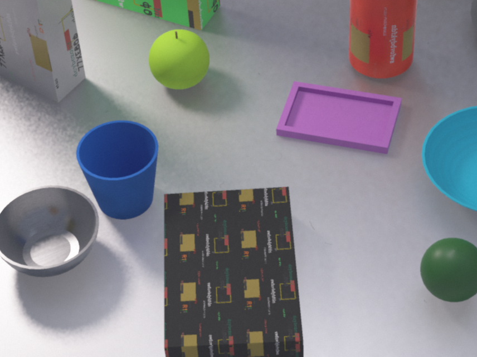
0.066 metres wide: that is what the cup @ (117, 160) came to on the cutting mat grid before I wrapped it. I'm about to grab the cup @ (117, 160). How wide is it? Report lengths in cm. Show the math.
Actual size = 6.6 cm (your figure)
No estimate is needed, so the answer is 6.6 cm.
